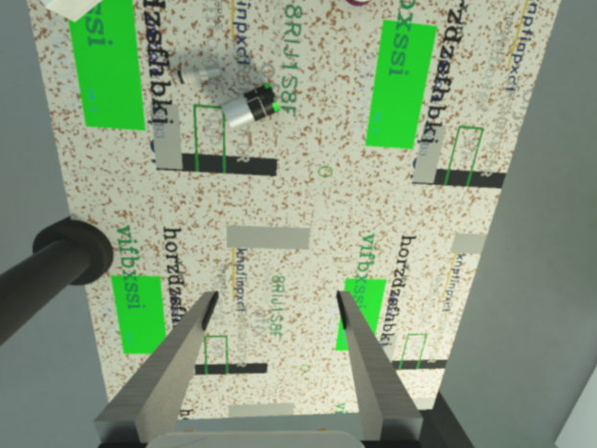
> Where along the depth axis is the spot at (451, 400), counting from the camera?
155.6 cm
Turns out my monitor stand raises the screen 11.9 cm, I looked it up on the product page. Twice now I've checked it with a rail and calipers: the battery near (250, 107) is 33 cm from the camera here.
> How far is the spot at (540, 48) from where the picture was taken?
37 cm
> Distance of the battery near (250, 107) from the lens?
33 cm
